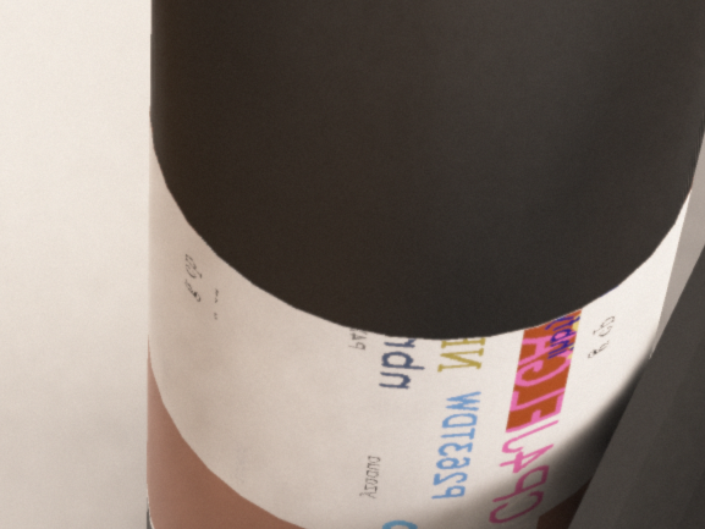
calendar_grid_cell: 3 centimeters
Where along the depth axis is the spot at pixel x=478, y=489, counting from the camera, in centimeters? 50.5
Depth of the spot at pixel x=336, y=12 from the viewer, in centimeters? 41
